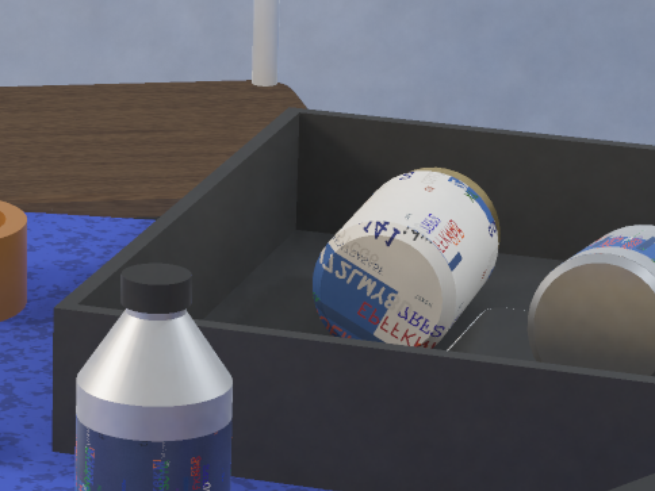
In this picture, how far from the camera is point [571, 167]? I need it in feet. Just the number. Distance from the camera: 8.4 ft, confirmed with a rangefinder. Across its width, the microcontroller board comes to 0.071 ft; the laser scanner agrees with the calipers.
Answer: 8.4
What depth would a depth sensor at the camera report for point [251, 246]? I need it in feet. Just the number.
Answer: 8.3
